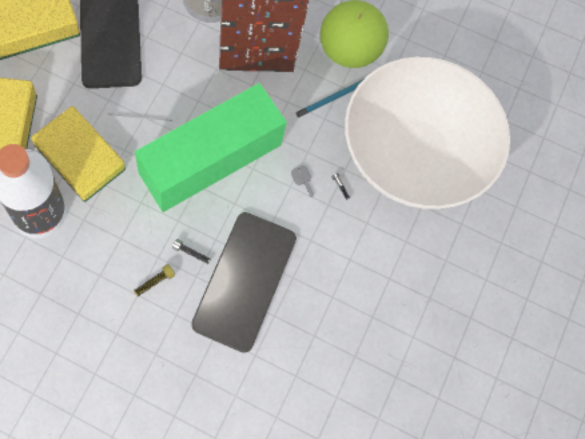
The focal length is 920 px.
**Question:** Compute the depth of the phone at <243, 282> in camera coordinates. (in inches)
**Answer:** 39.2 in

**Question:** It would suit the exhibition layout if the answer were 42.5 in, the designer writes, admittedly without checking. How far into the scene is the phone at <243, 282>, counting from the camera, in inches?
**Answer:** 39.2 in

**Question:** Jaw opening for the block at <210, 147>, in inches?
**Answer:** 3 in

